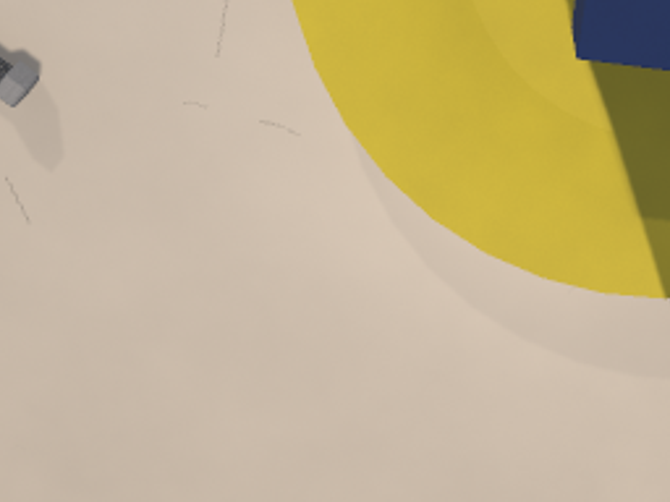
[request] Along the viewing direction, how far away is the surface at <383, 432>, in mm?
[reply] 431
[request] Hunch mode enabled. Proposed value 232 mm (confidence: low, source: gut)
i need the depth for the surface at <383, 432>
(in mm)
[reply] 431
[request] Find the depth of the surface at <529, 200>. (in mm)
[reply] 371
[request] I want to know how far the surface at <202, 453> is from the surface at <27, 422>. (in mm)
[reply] 62
